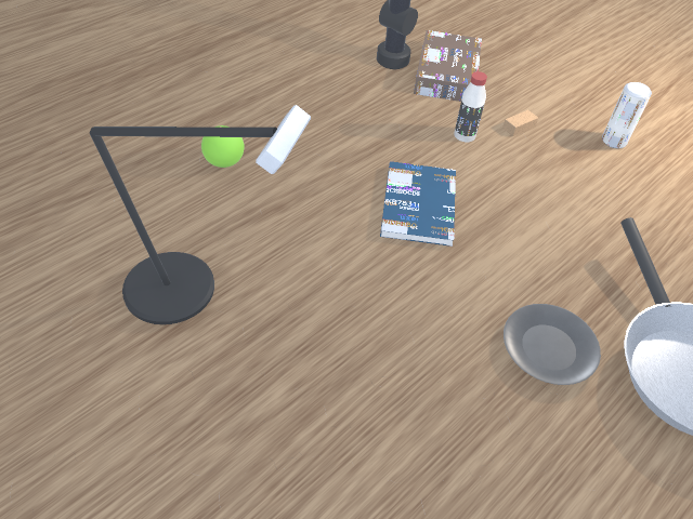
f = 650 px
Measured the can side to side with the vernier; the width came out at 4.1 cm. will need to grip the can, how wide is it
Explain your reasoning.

Physical span ≈ 4.1 cm (your figure)
No estimate is needed, so the answer is 4.1 cm.
